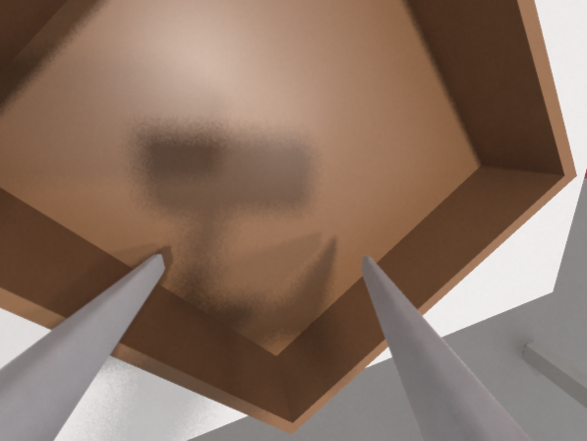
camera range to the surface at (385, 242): 132 mm
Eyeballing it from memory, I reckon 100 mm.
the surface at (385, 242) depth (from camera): 132 mm
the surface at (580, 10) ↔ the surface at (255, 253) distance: 192 mm
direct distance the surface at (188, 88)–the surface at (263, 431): 1587 mm
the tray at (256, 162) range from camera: 100 mm
